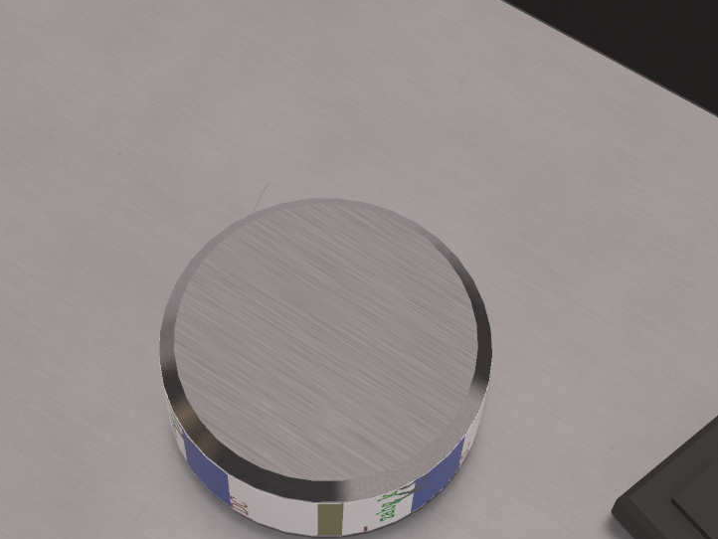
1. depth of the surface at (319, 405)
The camera is 0.45 m from the surface at (319, 405).
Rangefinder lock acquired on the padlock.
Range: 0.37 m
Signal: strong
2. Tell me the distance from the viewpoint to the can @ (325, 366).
I'd say 0.455 m.
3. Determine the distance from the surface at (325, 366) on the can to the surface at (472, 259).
Around 0.073 m.
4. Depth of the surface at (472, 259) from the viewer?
Close to 0.509 m.
